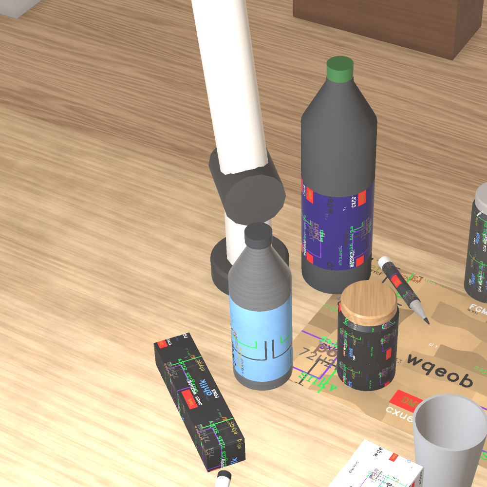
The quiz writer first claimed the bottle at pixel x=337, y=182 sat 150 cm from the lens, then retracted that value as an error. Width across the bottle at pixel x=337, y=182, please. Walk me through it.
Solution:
Distance from the camera: about 152.8 cm
Edge pixels: (301, 175), (374, 175)
Apparent span = 374 - 301 = 73 px
Focal length: about 1300 px
Actual span = distance from the camera * apparent span / focal length = 152.8 * 73 / 1300 = 8.6 cm
